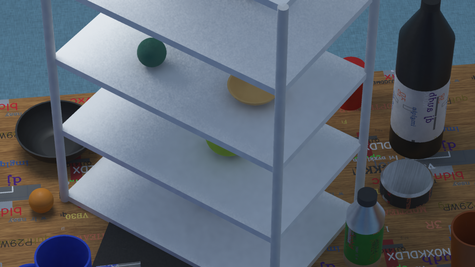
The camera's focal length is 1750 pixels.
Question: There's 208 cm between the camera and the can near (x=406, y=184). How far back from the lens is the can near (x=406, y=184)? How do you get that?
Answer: Depth = 208.0 cm (given)
So the depth is 208.0 cm.
